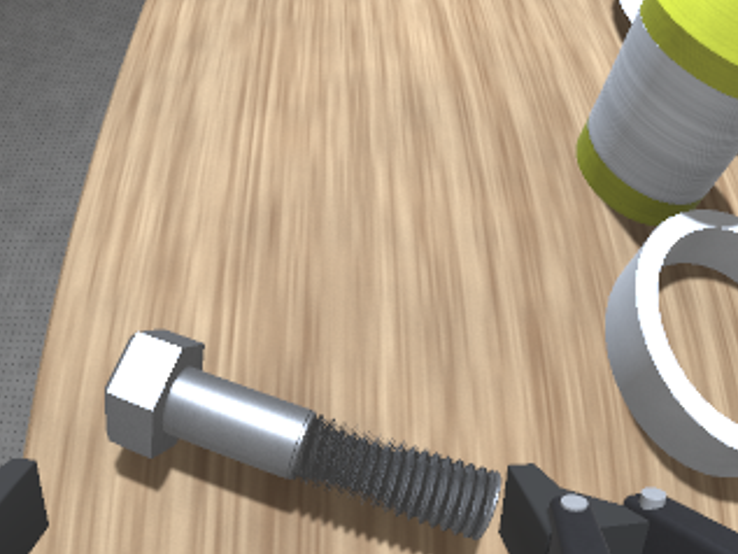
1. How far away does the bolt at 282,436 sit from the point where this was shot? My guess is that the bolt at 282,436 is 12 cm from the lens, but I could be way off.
14.9 cm.
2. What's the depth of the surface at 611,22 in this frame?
30.1 cm.
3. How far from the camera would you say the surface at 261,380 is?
18.2 cm.
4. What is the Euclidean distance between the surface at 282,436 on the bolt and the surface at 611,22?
27.9 cm.
